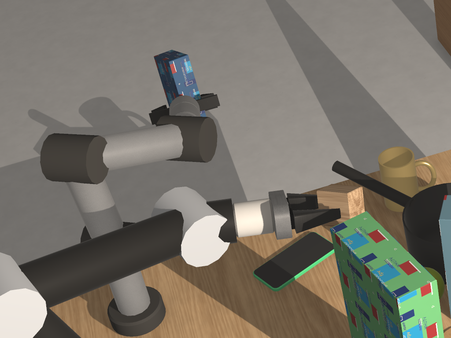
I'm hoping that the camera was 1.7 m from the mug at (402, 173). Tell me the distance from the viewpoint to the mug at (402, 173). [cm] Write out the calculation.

Physical size ≈ 11.8 cm
Edge pixels: (378, 157), (434, 185)
Size in pixels = √((434 − 378)² + (185 − 157)²) = 63 px
Focal length ≈ 1130 px
Depth = focal length × physical size / size in pixels = 1130 × 11.8 / 63 = 211.7 cm
